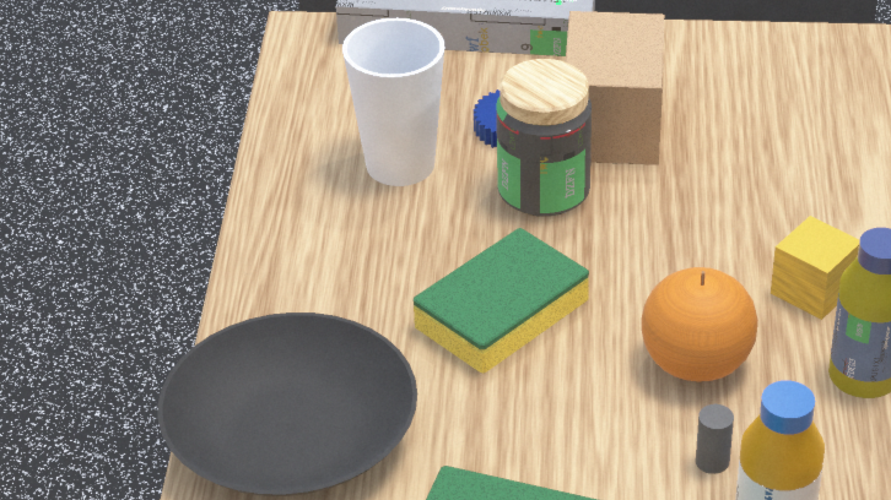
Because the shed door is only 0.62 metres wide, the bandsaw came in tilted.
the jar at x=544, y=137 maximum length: 0.109 metres
